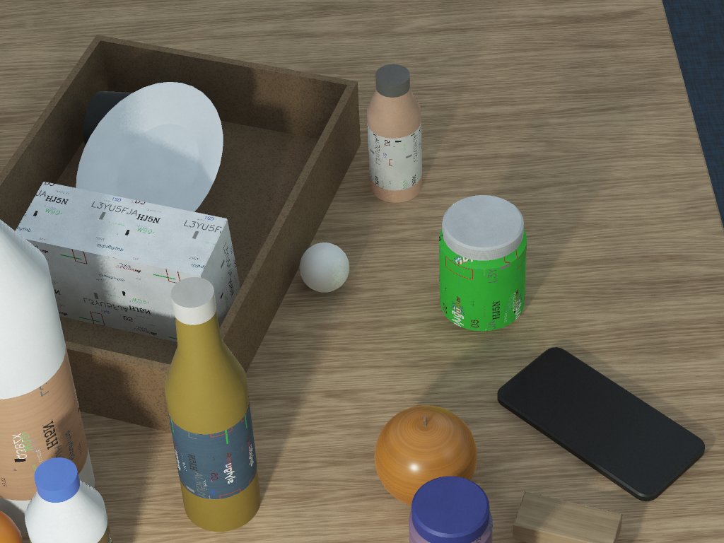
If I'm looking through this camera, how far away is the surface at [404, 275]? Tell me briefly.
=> The camera depth at the surface at [404, 275] is 5.3 ft.
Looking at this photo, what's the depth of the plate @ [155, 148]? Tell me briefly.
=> The camera depth at the plate @ [155, 148] is 5.4 ft.
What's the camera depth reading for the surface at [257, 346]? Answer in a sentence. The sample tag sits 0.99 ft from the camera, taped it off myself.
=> Relative to the camera, the surface at [257, 346] sits at a depth of 5.2 ft.
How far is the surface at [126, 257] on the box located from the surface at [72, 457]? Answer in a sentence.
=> The surface at [126, 257] on the box and the surface at [72, 457] are 0.6 ft apart.
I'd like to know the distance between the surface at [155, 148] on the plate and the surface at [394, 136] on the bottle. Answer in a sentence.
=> In the real scene, the surface at [155, 148] on the plate and the surface at [394, 136] on the bottle are separated by 0.7 ft, point to point.
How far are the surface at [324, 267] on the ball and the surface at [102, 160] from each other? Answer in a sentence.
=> As the crow flies, the surface at [324, 267] on the ball to the surface at [102, 160] is 0.8 ft.
